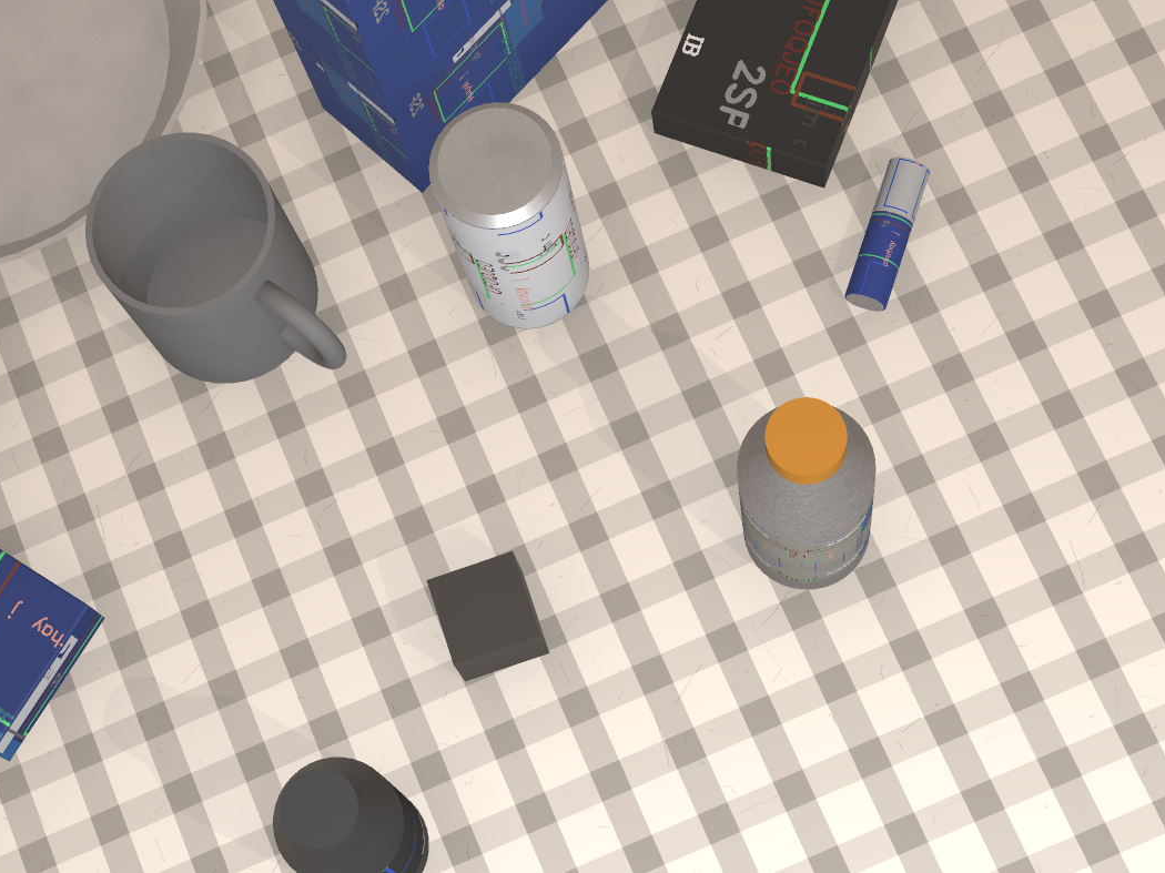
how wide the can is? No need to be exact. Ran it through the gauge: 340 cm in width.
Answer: 340 cm can't be right. It looks like about 5 cm.
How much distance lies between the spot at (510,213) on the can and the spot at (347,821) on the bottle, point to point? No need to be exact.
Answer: 24 cm
